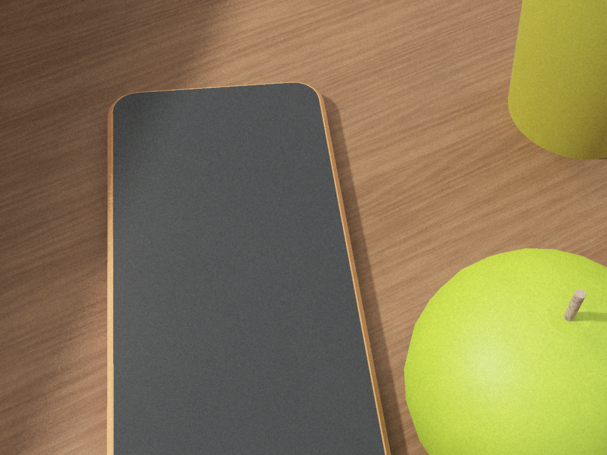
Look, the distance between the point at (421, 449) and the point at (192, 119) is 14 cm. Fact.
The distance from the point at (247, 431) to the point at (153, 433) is 2.6 cm.
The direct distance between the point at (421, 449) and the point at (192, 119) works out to 14 cm.
